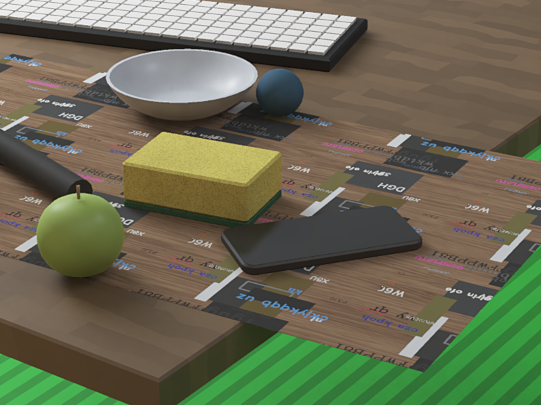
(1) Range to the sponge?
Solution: That's 1.28 m.
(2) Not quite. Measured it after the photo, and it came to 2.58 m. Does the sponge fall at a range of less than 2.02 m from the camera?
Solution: no
